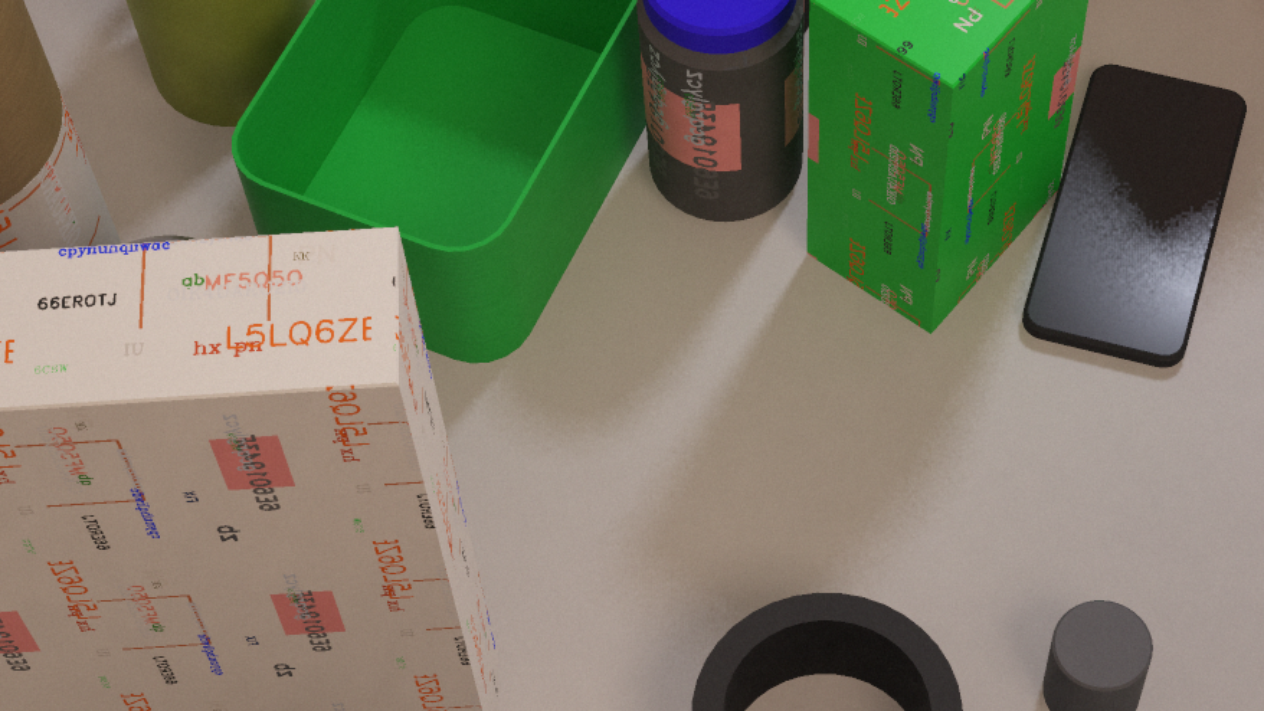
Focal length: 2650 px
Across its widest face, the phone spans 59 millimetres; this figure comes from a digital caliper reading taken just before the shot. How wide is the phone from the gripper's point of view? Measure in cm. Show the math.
Actual size = 5.9 cm (given)
No estimate is needed, so the answer is 5.9 cm.
